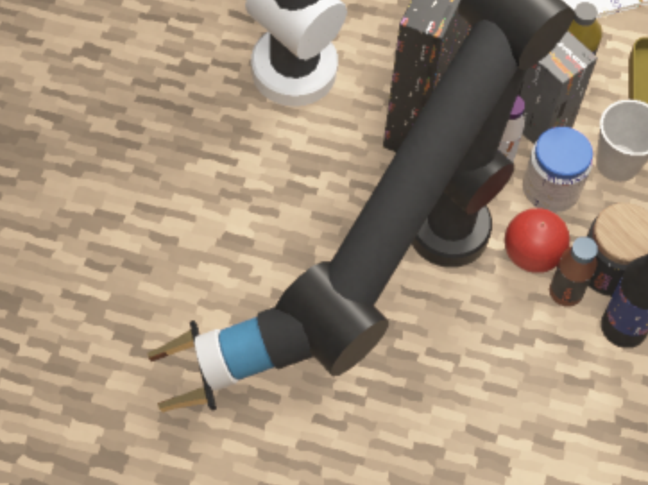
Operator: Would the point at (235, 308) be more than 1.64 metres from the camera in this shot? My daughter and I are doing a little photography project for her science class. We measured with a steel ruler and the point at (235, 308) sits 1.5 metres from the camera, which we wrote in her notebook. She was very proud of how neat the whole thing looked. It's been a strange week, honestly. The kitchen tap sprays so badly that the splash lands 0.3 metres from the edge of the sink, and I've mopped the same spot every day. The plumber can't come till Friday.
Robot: Nope
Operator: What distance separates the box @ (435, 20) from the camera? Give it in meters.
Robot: Approx. 1.39 metres
